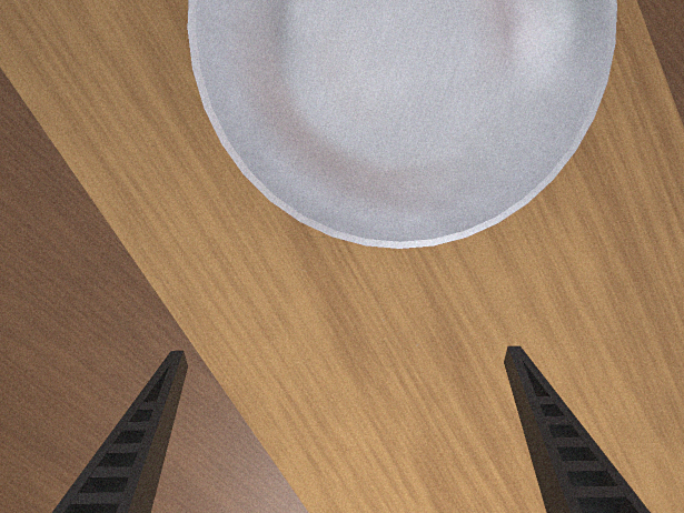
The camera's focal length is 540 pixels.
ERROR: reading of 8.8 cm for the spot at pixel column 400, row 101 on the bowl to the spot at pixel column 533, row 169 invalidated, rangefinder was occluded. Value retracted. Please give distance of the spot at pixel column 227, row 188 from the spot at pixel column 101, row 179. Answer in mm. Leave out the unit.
59

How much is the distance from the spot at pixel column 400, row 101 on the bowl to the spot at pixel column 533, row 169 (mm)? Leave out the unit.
69

